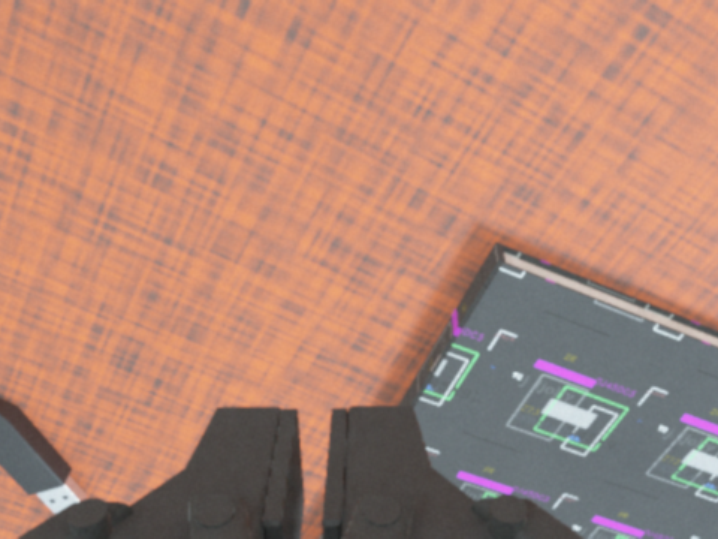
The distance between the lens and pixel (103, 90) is 19.4 centimetres.
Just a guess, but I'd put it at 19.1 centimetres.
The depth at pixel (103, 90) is 19.4 centimetres.
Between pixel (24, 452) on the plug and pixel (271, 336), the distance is 9.3 centimetres.
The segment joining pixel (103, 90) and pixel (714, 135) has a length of 15.4 centimetres.
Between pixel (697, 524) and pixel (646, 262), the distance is 10.3 centimetres.
